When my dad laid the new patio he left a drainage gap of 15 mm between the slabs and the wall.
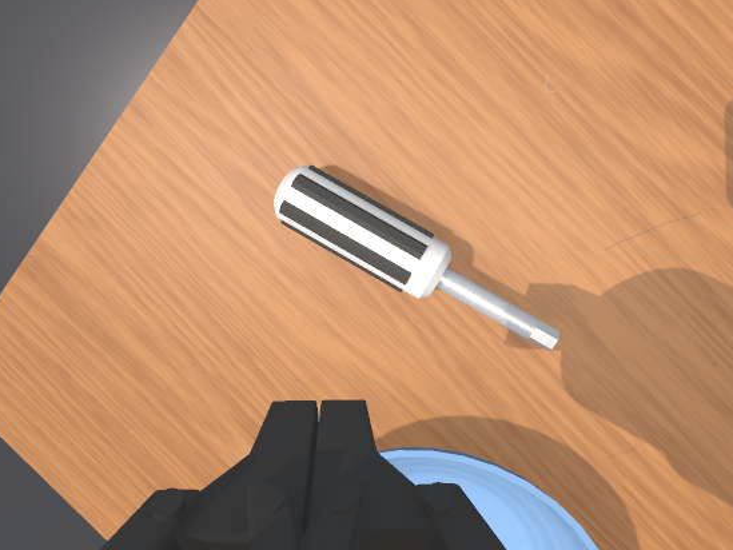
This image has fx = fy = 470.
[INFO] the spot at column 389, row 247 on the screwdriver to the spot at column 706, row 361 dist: 132 mm
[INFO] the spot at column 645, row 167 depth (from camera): 169 mm
